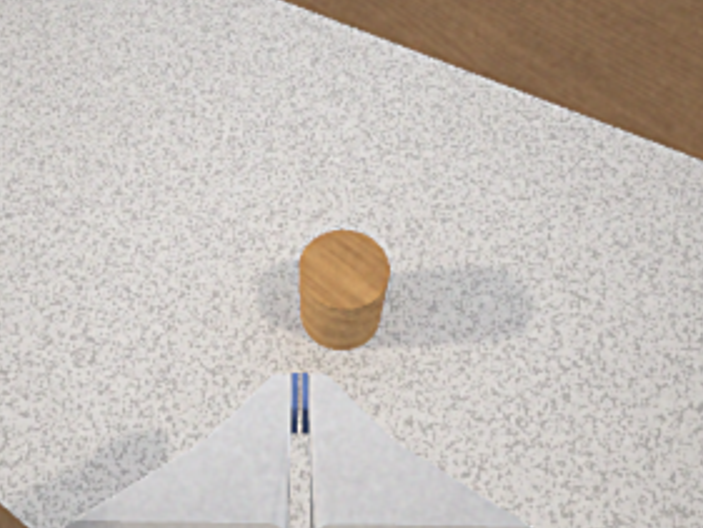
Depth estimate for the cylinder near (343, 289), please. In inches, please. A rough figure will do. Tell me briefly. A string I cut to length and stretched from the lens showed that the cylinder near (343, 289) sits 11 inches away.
According to the information above, 11 inches.

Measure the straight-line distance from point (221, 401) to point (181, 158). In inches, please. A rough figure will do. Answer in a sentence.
It comes to 6 inches.

